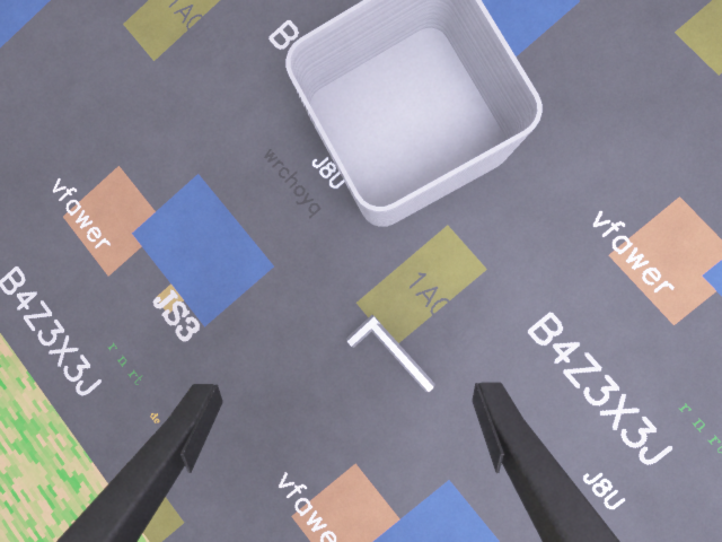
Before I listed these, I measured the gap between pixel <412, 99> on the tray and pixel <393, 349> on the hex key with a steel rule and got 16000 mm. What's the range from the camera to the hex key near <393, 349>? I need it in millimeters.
~212 mm
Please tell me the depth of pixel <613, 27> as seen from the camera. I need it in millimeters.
~214 mm
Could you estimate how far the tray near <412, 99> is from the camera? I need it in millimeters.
~220 mm
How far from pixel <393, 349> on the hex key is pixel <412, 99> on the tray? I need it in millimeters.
16000 mm can't be right. It looks like about 158 mm.
